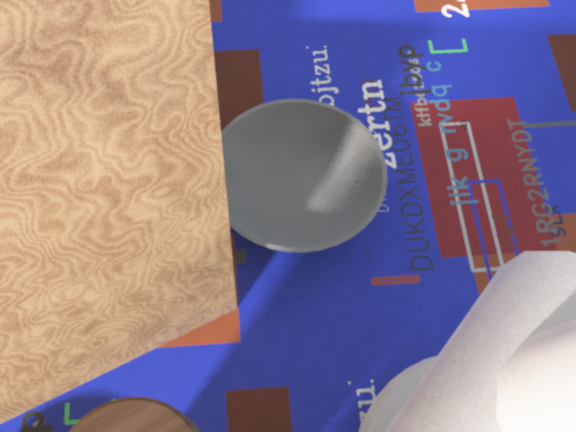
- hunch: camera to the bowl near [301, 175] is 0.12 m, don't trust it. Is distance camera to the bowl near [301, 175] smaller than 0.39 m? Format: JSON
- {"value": false}
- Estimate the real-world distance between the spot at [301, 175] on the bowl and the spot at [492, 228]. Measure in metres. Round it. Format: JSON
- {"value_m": 0.13}
